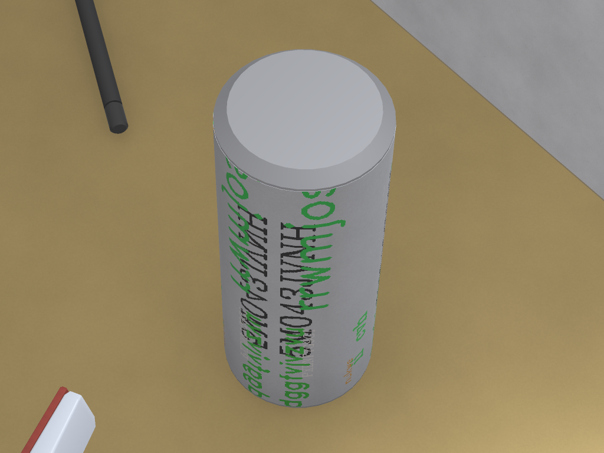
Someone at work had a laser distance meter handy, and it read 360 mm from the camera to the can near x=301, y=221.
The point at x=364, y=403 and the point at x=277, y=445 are 30 mm apart.
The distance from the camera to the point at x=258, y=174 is 351 mm.
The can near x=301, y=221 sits 360 mm from the camera.
